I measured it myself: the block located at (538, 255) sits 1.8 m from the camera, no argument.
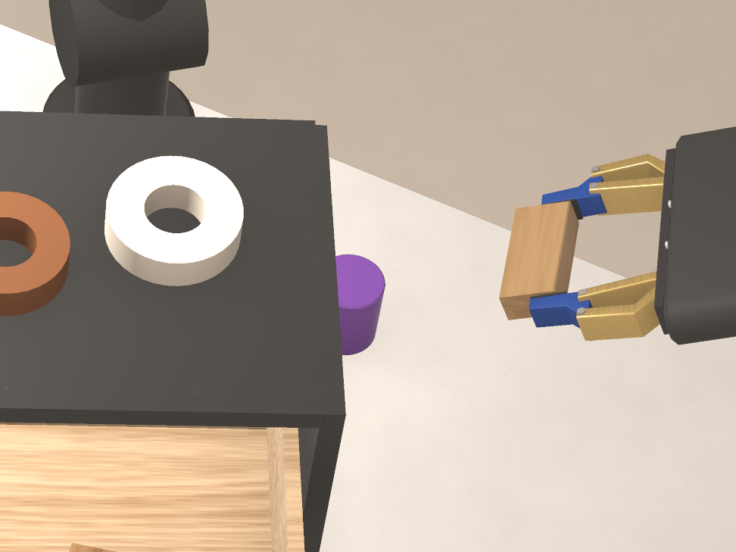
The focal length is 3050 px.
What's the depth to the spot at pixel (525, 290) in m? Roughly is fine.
1.8 m.
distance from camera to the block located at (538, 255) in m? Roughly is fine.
1.8 m.
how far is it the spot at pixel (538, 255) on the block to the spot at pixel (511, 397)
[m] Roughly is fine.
0.1 m.
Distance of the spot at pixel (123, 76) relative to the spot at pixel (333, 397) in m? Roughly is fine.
0.3 m.
